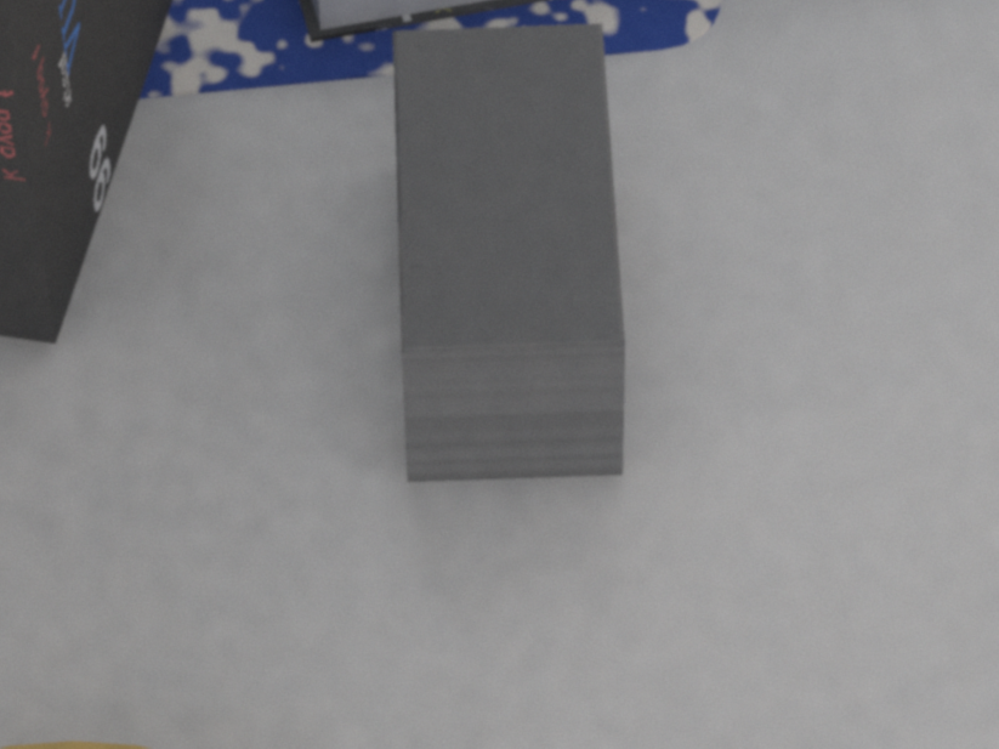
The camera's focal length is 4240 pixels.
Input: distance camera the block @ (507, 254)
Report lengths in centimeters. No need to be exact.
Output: ~62 centimetres
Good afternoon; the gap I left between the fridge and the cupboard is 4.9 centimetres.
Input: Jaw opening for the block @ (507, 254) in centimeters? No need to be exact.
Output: ~3 centimetres
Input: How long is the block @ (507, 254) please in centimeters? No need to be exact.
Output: ~7 centimetres
